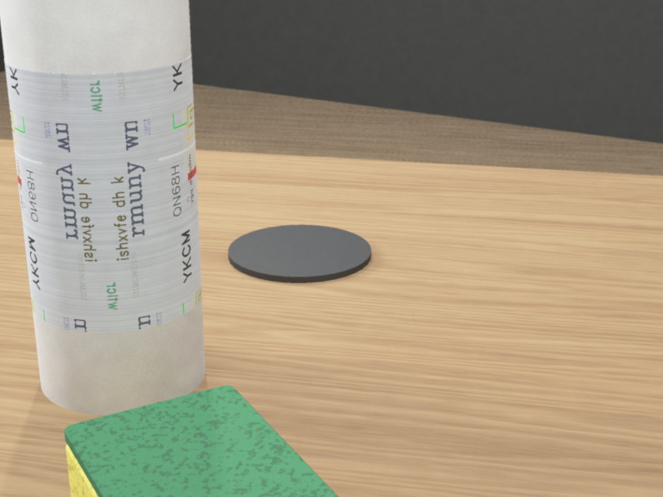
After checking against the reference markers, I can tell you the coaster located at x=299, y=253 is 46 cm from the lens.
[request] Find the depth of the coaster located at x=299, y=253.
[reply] 46 cm
